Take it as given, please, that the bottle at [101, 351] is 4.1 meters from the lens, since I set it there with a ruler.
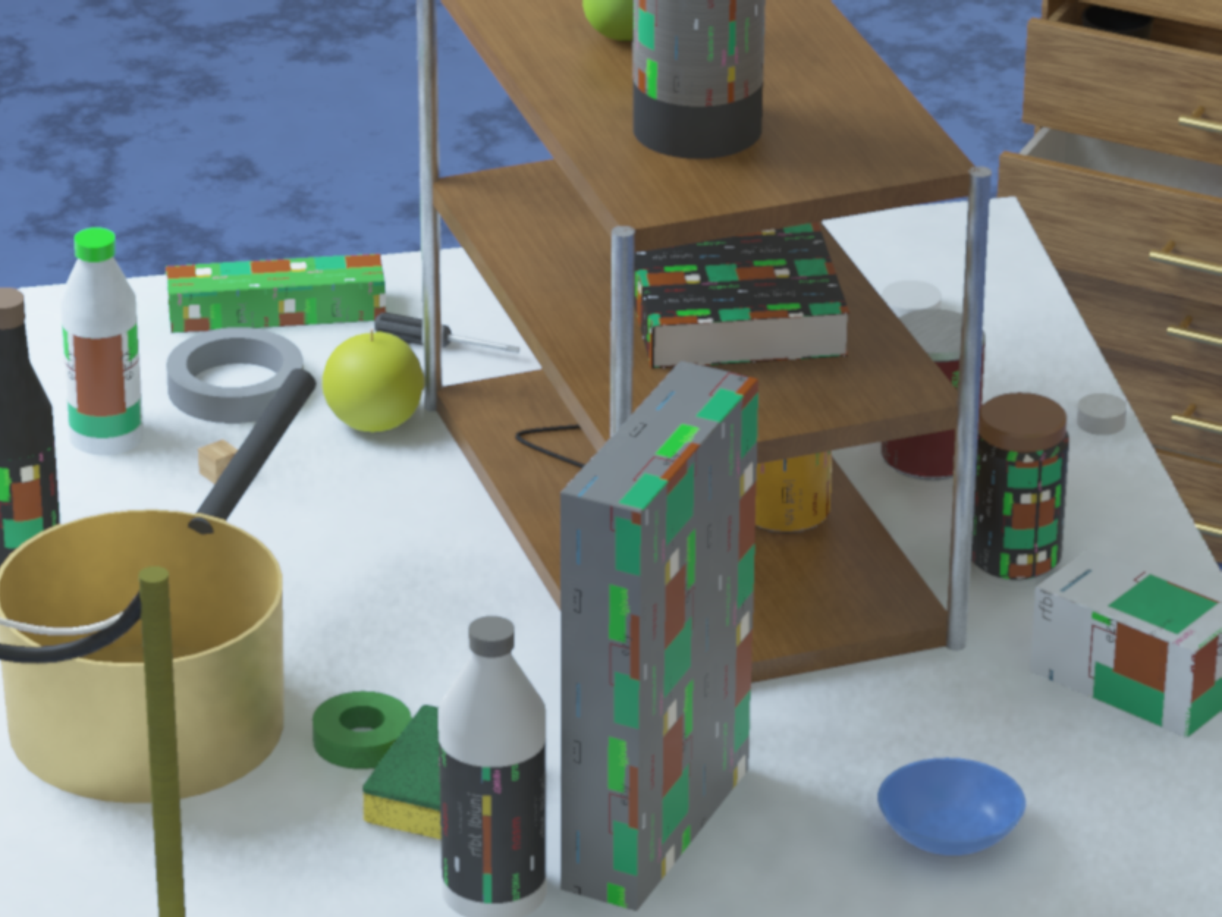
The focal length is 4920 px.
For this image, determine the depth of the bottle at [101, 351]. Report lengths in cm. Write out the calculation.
Distance from the camera = 410.0 cm, as given
There's nothing to calculate: the depth is 410.0 cm.
